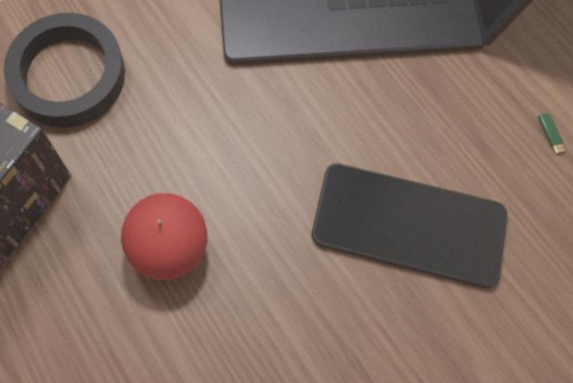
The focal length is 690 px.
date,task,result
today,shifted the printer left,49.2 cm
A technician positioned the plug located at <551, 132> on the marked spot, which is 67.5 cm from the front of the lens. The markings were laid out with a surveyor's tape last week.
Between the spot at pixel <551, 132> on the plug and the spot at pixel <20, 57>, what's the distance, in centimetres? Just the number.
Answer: 51.1
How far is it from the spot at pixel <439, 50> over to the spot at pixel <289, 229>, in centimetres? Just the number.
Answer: 23.8
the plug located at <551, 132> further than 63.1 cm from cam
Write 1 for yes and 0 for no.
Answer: 1
